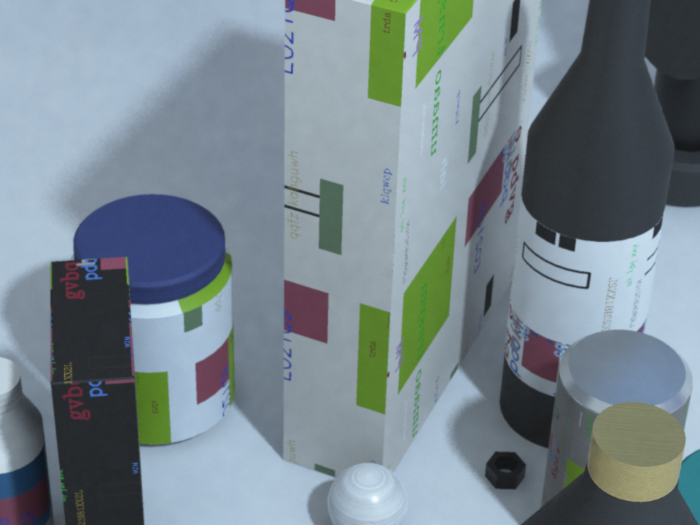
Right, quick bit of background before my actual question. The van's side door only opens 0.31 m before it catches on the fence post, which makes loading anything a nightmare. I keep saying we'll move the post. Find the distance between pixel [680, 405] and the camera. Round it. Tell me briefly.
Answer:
Roughly 0.88 m from the viewpoint.
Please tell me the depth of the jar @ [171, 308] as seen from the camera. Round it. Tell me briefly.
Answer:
Around 0.95 m.
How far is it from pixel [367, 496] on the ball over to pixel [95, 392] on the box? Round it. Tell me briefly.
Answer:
Looks like 0.18 m.
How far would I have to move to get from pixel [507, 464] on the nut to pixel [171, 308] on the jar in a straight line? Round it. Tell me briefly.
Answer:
Around 0.21 m, point to point.
